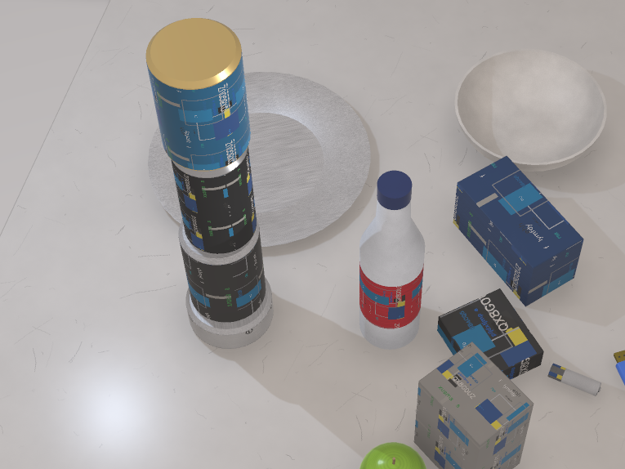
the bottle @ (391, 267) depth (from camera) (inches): 46.4
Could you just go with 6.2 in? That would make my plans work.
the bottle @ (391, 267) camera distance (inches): 46.4
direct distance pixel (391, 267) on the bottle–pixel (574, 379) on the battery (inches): 8.9
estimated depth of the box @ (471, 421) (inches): 43.8
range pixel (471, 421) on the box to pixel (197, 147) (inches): 12.9
